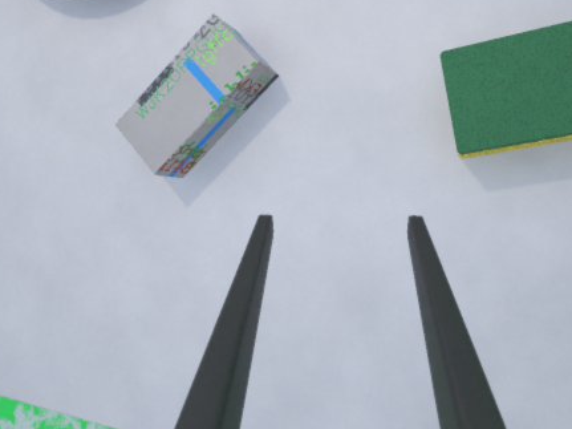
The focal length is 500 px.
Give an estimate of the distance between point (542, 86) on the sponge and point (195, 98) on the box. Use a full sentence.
The vector from point (542, 86) on the sponge to point (195, 98) on the box has a length of 21.6 centimetres.
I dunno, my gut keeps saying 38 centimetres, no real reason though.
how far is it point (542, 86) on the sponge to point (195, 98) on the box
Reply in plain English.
Straight-line distance, point (542, 86) on the sponge to point (195, 98) on the box: 21.6 centimetres.
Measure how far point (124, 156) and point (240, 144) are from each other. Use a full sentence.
The vector from point (124, 156) to point (240, 144) has a length of 10.2 centimetres.
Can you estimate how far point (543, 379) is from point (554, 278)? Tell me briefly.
The straight-line distance between point (554, 278) and point (543, 379) is 6 centimetres.
